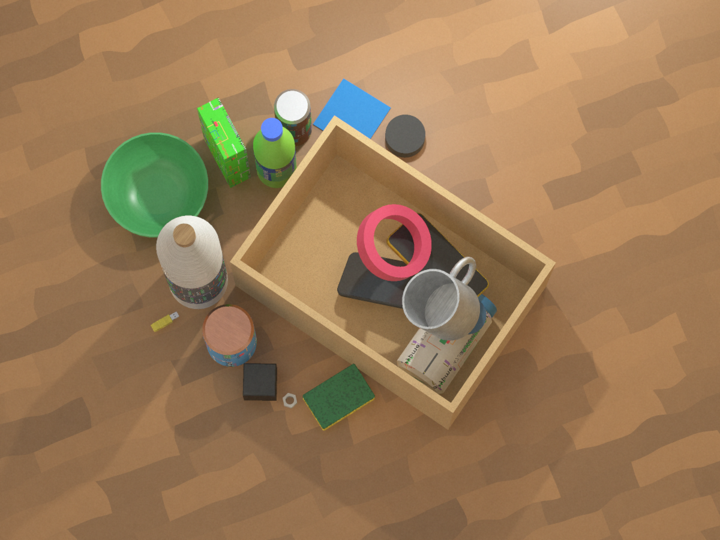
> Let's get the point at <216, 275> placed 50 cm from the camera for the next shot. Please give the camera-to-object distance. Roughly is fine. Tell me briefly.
It's about 337 cm away.
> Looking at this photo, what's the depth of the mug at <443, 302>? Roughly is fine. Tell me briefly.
It's 339 cm away.
